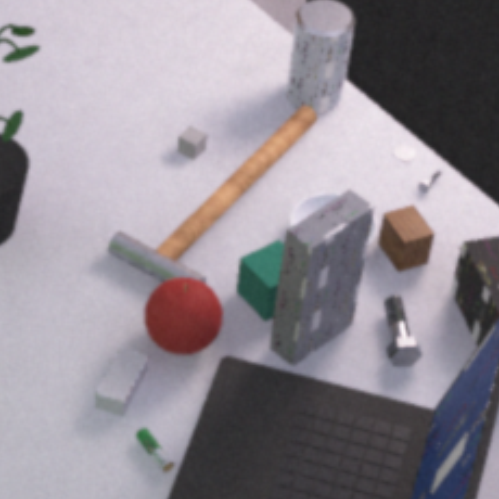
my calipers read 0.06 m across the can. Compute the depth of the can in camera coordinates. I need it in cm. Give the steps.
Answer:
Real size ≈ 6.0 cm (your figure)
Edges: (292, 51), (345, 60)
Size in pixels = √((345 - 292)² + (60 - 51)²) = 54 px
Focal length ≈ 1930 px
Depth = focal length · real size / size in pixels = 1930 · 6.0 / 54 = 214.4 cm
